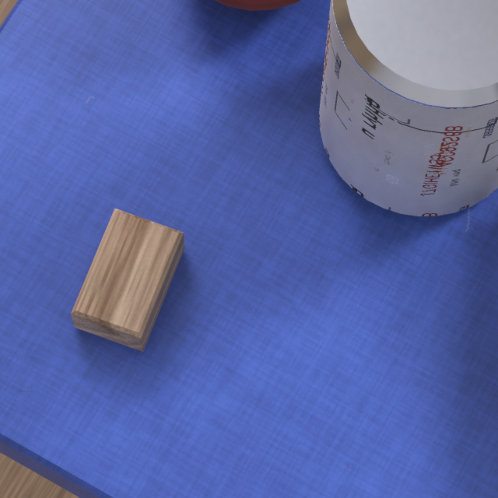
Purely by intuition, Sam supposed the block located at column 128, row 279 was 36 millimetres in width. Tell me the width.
I'd say 27 millimetres.

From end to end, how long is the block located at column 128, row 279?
close to 42 millimetres

